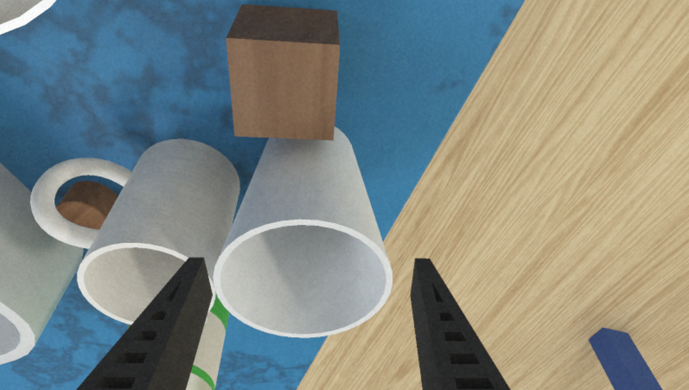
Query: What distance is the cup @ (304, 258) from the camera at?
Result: ~10.6 in
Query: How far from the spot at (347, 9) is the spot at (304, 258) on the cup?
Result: ~5.6 in
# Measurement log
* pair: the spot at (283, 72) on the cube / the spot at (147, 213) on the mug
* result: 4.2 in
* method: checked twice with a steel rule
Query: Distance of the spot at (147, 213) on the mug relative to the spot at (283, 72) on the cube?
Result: 4.2 in
